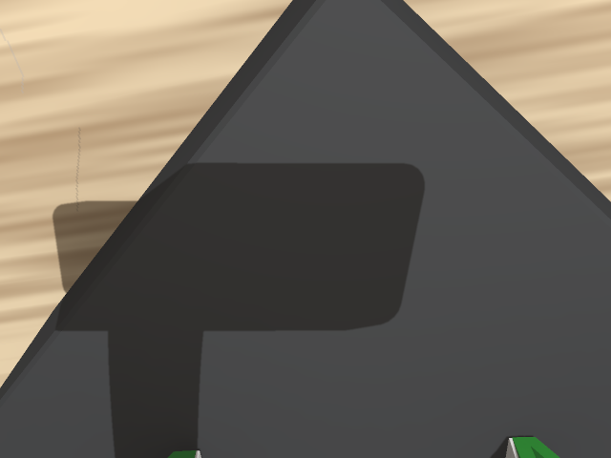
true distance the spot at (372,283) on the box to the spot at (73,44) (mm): 85
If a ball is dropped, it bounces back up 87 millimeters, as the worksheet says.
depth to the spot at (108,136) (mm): 134
